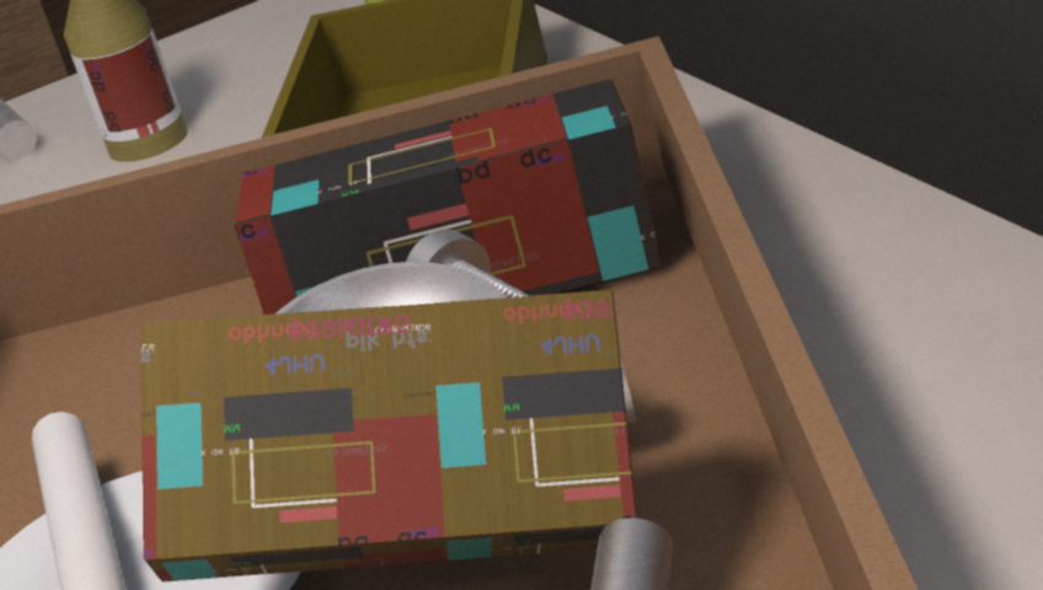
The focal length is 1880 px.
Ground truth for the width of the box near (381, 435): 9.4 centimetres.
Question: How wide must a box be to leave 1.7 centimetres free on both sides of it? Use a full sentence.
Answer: It works out to 12.8 centimetres.

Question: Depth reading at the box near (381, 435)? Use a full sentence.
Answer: Measured from the camera, the box near (381, 435) is 68 centimetres away.

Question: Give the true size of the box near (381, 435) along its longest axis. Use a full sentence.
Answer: The overall length of the box near (381, 435) works out to 17.5 centimetres.

